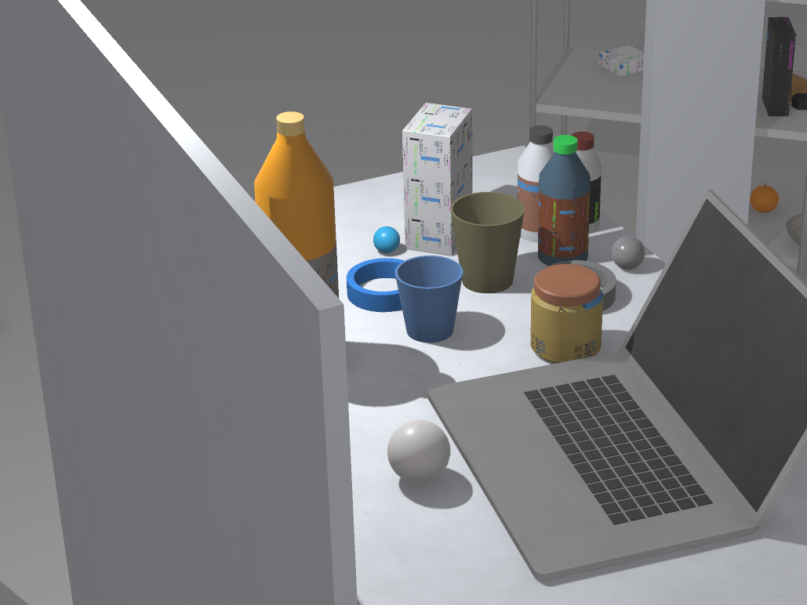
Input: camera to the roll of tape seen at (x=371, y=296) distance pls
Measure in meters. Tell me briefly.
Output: About 2.3 m.
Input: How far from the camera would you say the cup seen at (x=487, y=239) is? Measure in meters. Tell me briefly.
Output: Maybe 2.3 m.
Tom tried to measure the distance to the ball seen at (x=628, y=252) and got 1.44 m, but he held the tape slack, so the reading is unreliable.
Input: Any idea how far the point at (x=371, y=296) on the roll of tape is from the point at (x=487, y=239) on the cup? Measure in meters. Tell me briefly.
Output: Somewhere around 0.16 m.
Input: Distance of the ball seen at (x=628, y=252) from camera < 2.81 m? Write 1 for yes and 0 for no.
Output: 1
